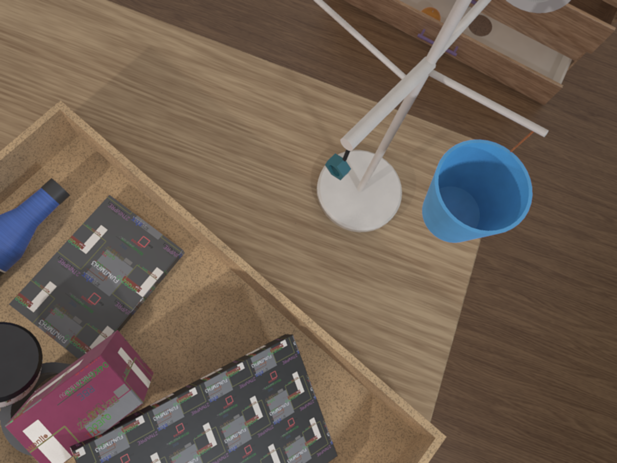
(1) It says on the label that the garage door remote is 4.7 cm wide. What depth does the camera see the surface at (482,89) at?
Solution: About 184.1 cm.
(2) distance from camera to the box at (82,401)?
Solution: About 50 cm.
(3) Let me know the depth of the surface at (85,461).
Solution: About 49 cm.
